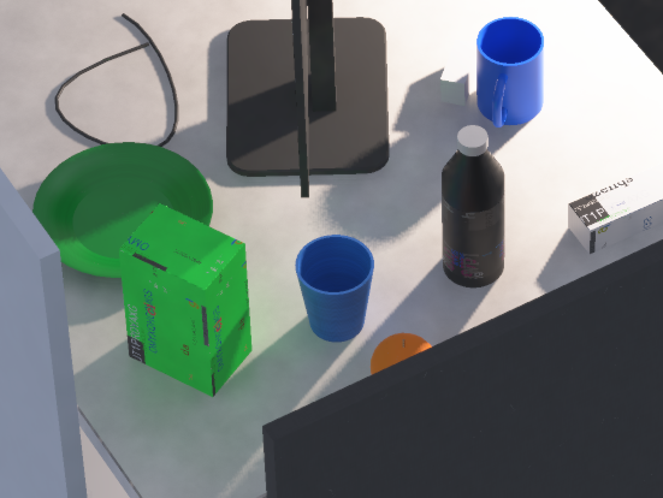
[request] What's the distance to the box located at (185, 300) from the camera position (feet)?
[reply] Approximately 14.6 ft
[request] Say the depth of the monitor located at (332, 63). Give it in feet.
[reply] Approximately 15.5 ft
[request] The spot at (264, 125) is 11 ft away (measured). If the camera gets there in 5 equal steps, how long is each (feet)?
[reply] 2.2 ft
